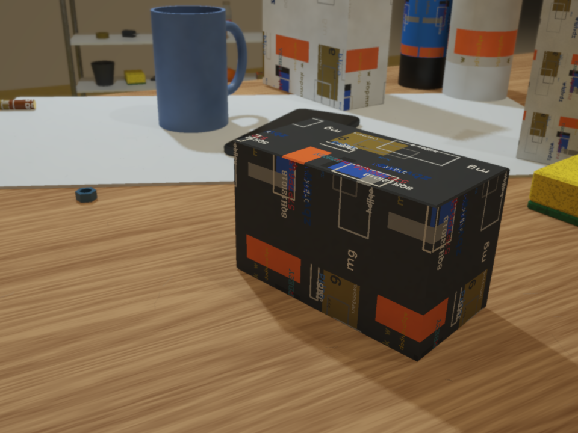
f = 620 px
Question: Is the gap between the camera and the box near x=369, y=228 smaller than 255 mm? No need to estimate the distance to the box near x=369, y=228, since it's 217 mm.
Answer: yes

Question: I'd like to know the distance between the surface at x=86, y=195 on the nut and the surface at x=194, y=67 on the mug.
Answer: The segment joining the surface at x=86, y=195 on the nut and the surface at x=194, y=67 on the mug has a length of 143 mm.

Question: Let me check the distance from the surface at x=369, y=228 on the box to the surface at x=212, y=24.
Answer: Measured point to point, the surface at x=369, y=228 on the box and the surface at x=212, y=24 are 272 mm apart.

